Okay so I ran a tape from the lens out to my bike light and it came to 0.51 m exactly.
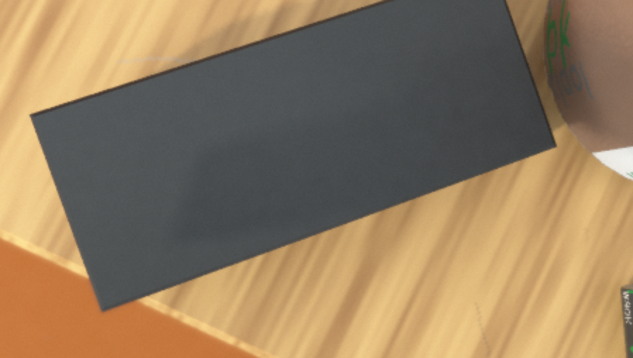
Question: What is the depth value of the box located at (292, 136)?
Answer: 0.163 m

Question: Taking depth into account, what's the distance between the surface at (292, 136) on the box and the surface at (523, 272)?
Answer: 0.068 m

